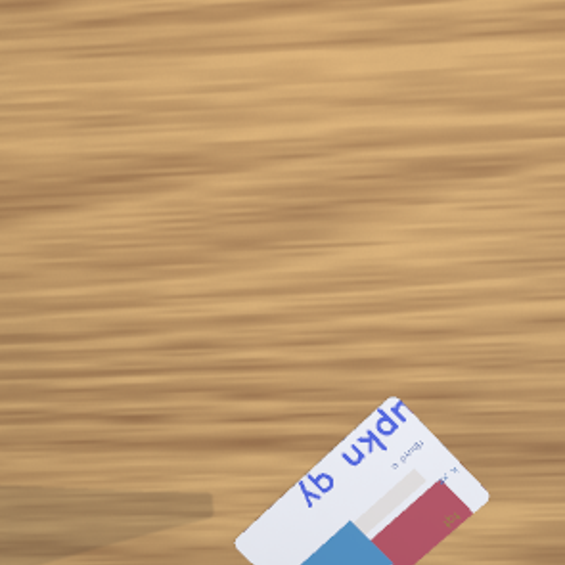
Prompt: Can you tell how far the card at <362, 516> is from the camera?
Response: 200 millimetres

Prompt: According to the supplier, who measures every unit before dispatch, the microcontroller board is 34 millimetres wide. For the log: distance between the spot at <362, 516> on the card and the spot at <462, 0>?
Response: 182 millimetres

